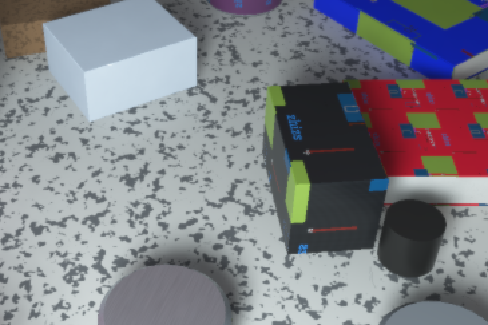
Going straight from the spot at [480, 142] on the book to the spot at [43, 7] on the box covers 43 cm.
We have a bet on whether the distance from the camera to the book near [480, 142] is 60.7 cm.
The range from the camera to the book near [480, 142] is 61.5 cm.
